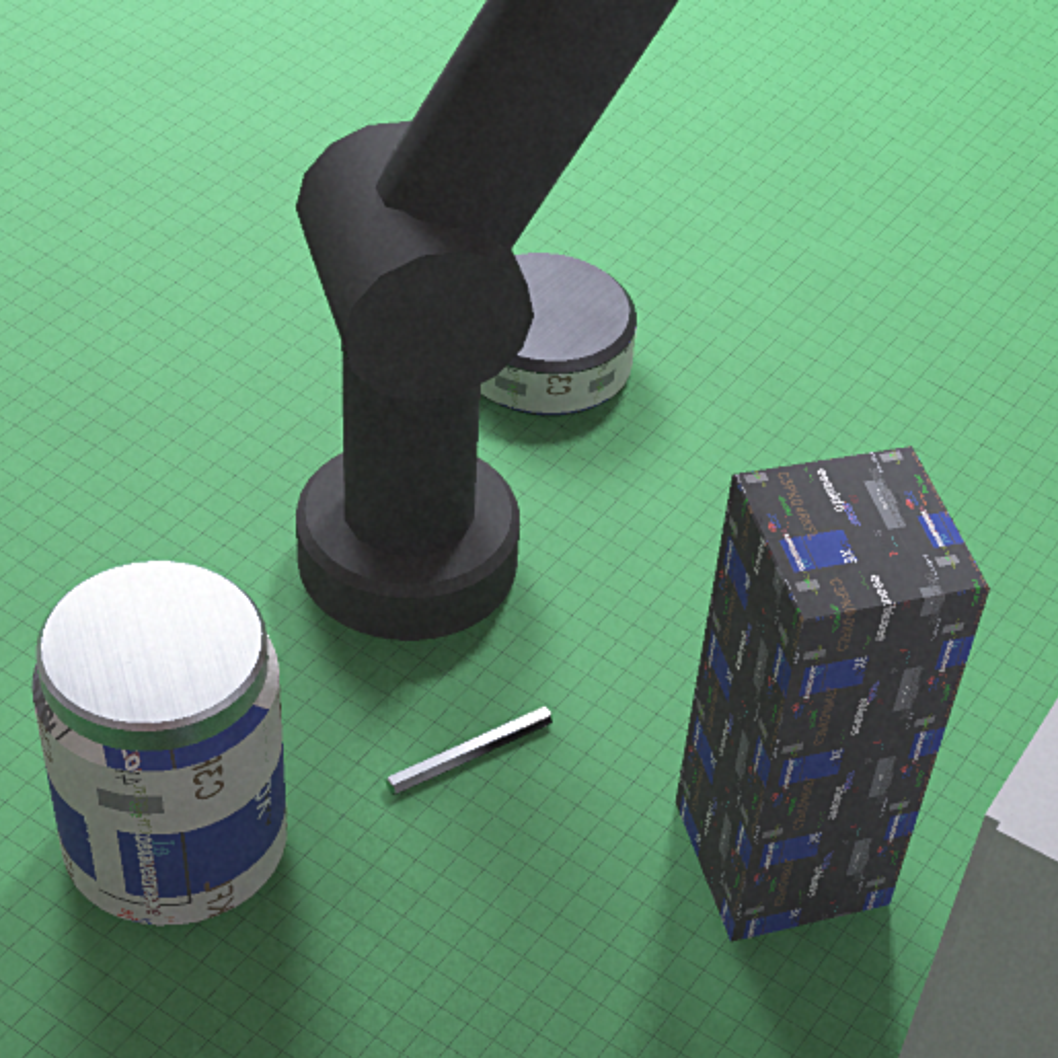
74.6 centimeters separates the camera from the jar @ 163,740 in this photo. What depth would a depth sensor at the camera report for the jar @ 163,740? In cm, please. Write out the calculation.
Distance from the camera = 74.6 cm (from the question)
There's nothing to calculate: the depth is 74.6 cm.
